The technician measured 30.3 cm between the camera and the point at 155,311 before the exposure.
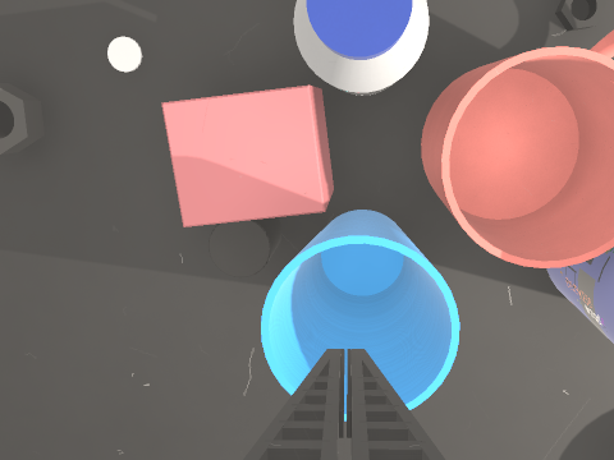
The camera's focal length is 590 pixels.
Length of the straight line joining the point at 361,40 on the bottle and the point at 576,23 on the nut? 15 cm
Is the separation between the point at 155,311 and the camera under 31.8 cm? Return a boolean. True
